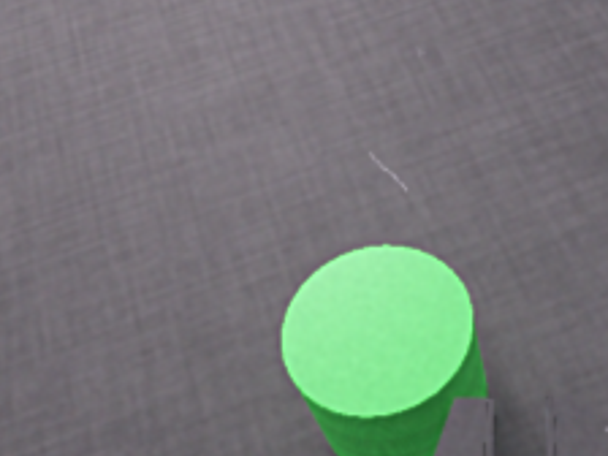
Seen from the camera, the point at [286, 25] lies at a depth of 22.9 centimetres.
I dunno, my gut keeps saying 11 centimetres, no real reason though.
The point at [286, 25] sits 22.9 centimetres from the camera.
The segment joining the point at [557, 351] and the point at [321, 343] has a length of 4.4 centimetres.
